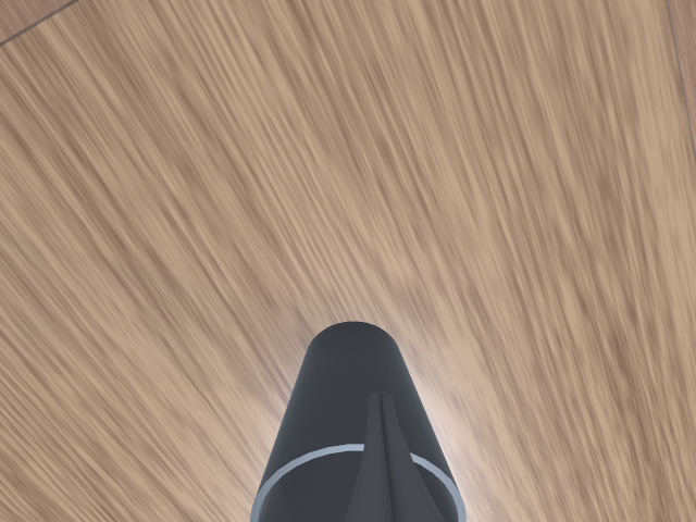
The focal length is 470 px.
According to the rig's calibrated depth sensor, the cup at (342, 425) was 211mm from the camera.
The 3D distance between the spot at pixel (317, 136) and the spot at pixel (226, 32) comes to 73mm.
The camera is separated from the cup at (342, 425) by 211mm.
